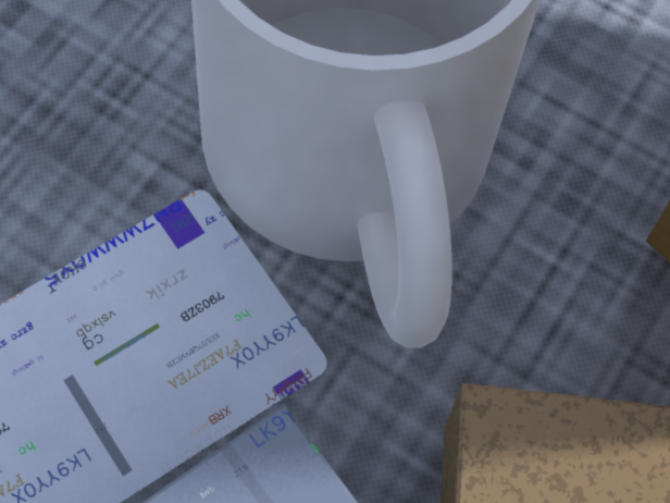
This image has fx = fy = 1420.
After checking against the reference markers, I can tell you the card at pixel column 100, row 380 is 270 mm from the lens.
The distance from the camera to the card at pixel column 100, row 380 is 270 mm.
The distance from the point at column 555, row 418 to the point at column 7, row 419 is 101 mm.
